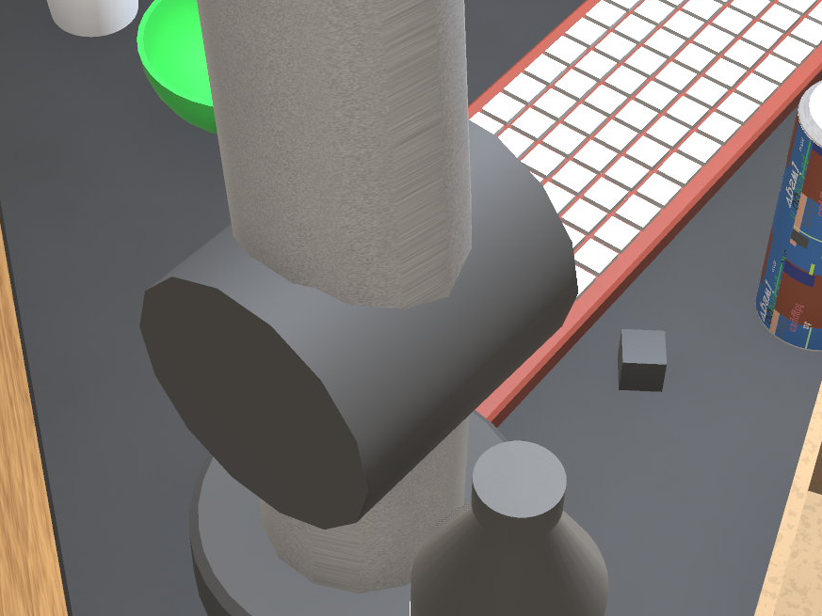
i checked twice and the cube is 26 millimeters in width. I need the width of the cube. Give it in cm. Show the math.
Actual span = 2.6 cm (given)
So the width is 2.6 cm.
